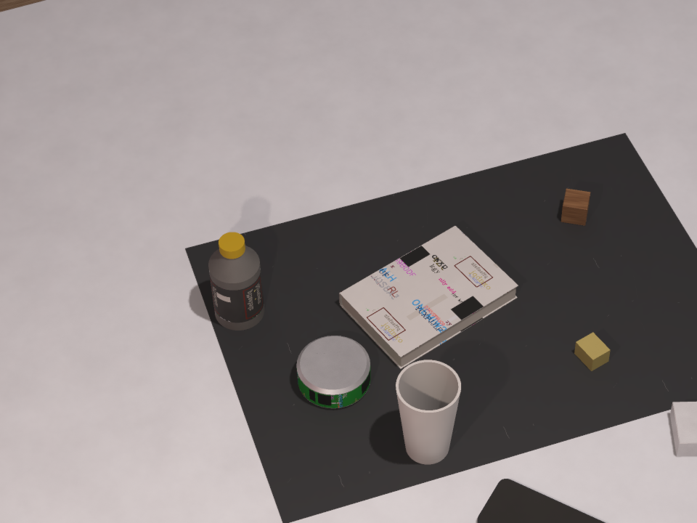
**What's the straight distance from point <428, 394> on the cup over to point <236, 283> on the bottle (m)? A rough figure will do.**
Approx. 0.3 meters.

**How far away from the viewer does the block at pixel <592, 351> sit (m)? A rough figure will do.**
Approx. 2 meters.

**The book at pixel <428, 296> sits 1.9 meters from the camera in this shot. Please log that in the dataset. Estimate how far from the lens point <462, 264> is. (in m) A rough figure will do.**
Approx. 1.9 meters.

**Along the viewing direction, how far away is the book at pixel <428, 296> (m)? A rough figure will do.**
1.9 meters.

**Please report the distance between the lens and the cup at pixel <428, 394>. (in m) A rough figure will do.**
Approx. 1.8 meters.

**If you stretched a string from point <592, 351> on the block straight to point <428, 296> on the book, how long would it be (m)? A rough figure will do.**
Approx. 0.2 meters.

